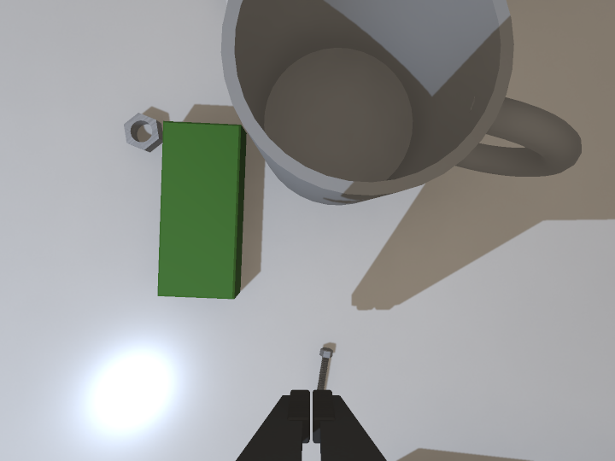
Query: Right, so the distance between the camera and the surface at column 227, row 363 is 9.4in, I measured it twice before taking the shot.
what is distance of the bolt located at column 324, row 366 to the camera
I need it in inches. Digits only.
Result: 9.2
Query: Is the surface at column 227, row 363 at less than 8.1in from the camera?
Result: No
